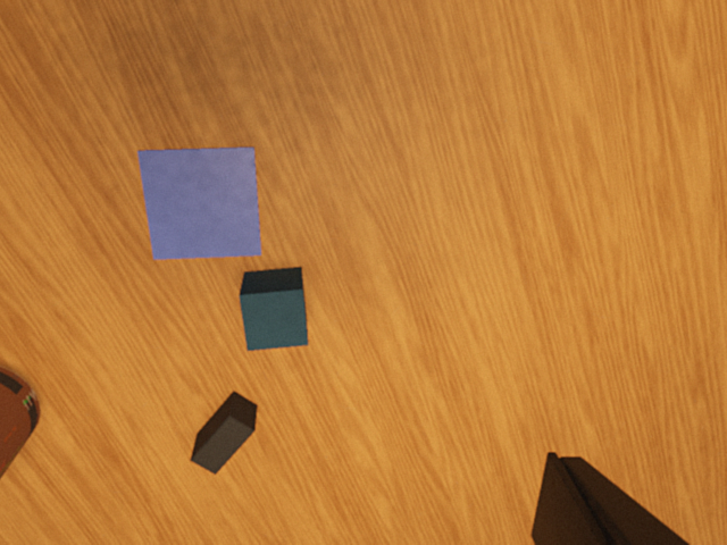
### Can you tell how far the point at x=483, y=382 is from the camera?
Roughly 38.6cm.

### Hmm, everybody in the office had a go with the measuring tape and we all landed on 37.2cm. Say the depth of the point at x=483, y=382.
37.2cm, going by the figure you gave.

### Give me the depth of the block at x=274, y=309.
29.5cm from the camera.

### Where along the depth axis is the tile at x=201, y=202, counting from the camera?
It's 30.1cm away.

